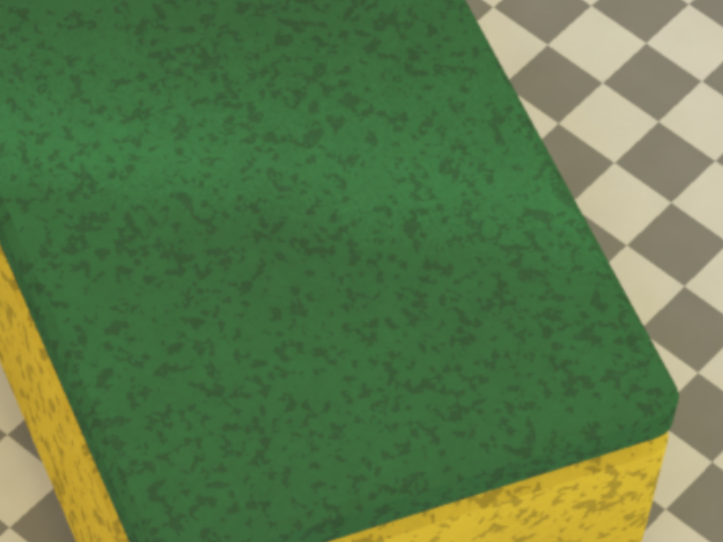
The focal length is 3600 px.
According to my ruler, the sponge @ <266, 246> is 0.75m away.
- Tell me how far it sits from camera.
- 0.75m
